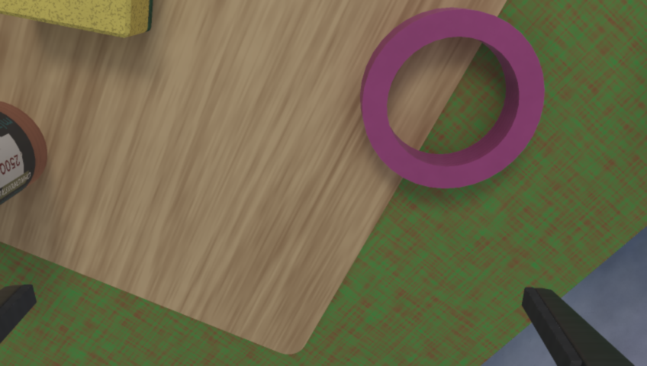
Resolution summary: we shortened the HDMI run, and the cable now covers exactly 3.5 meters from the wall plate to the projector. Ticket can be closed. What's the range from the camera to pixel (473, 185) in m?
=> Relative to the camera, pixel (473, 185) sits at a depth of 0.34 meters.
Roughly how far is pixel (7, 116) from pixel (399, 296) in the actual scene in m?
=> Taking depth into account, pixel (7, 116) and pixel (399, 296) are 0.28 meters apart.
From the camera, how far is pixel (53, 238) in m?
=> In camera coordinates, pixel (53, 238) has a depth of 0.36 meters.
